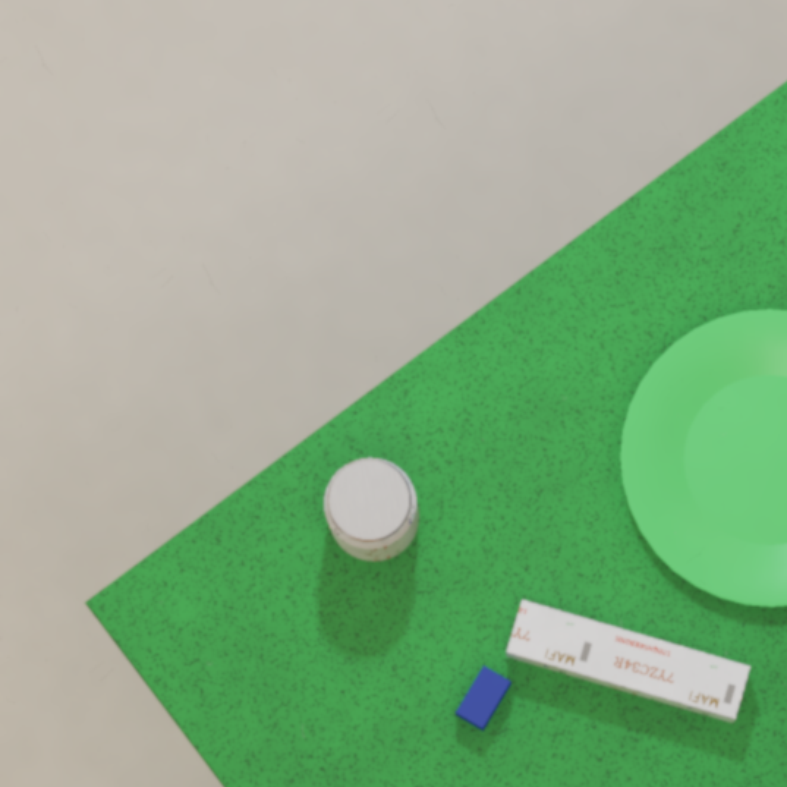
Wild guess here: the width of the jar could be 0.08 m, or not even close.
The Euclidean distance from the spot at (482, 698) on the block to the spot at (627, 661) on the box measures 0.12 m.
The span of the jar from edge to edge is 0.07 m.
